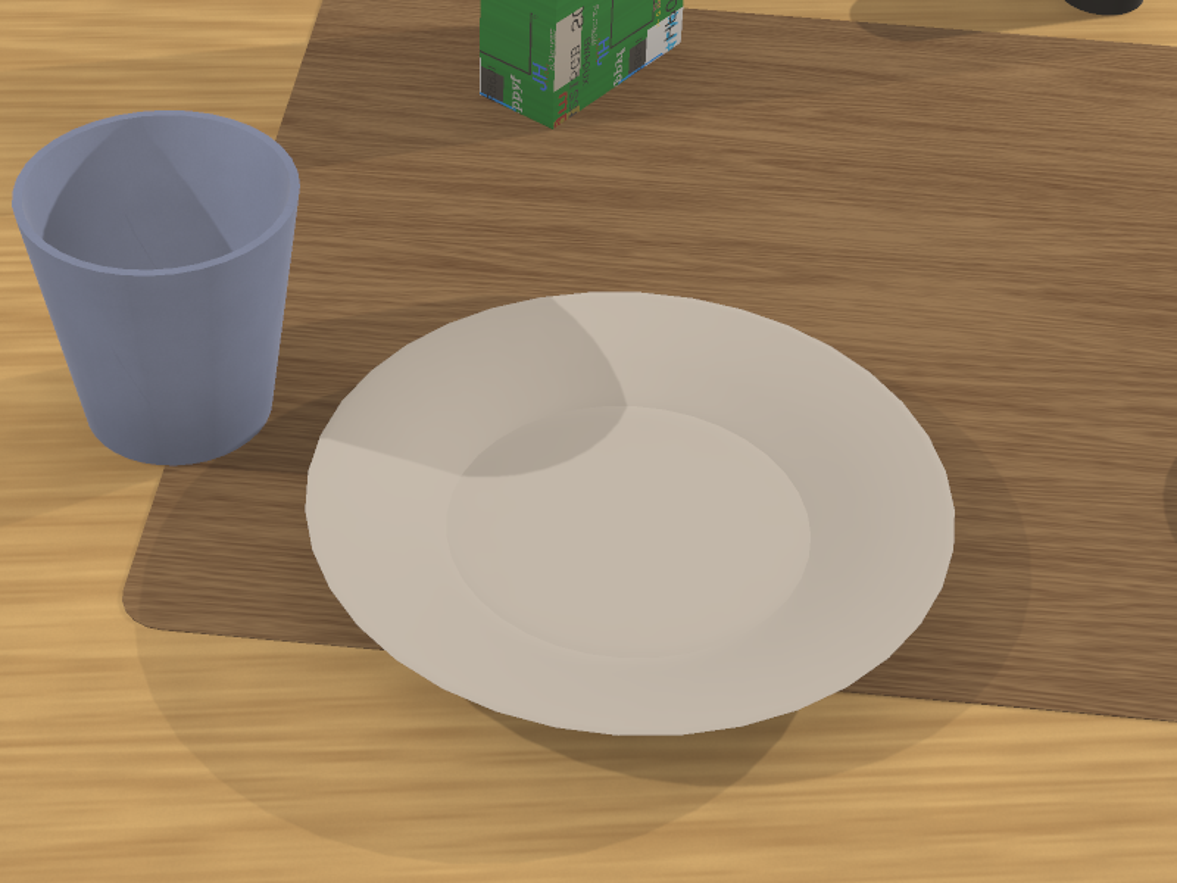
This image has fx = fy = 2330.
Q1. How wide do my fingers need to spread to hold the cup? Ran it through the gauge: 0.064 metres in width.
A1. 0.064 metres

